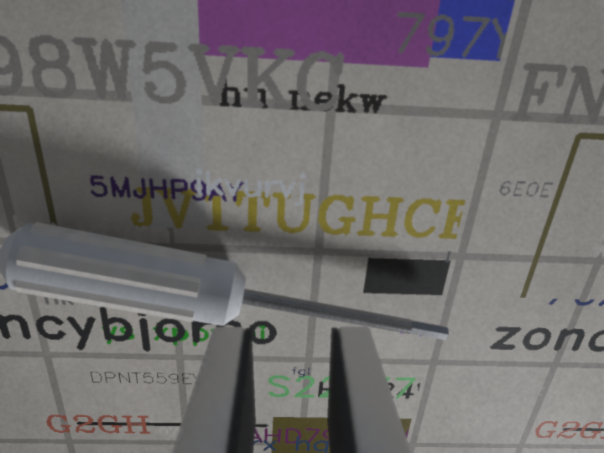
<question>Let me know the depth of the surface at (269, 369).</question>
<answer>0.138 m</answer>
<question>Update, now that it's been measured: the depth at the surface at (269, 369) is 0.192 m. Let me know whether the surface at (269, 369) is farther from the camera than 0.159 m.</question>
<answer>yes</answer>
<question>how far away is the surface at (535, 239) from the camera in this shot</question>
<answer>0.167 m</answer>
